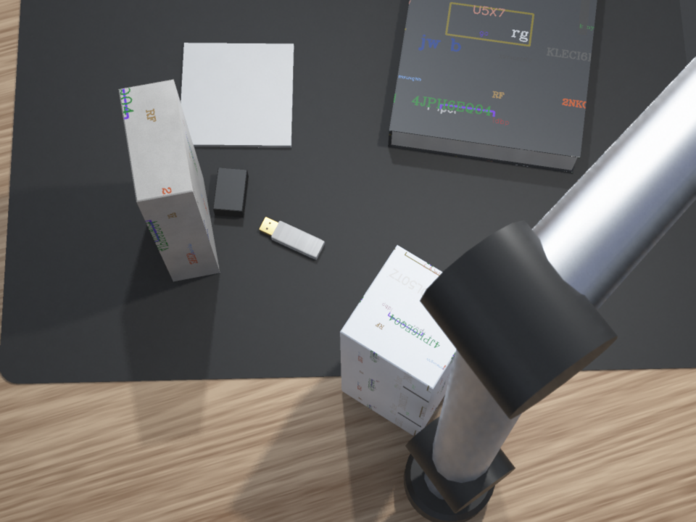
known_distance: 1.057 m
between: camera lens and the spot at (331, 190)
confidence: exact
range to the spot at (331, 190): 1.057 m
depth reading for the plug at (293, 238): 1.037 m
